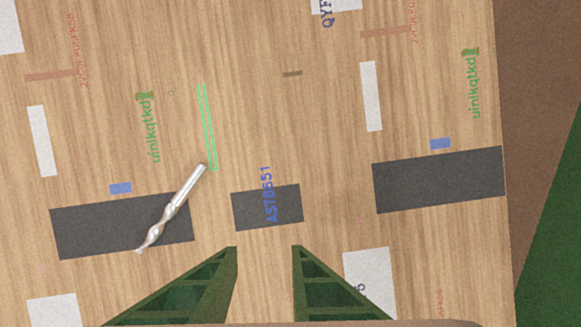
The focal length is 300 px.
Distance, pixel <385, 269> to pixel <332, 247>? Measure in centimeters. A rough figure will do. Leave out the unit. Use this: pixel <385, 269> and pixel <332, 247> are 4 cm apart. 4
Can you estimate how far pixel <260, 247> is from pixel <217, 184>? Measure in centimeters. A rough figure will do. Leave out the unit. 5
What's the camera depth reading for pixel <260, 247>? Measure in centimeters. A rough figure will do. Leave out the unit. 20
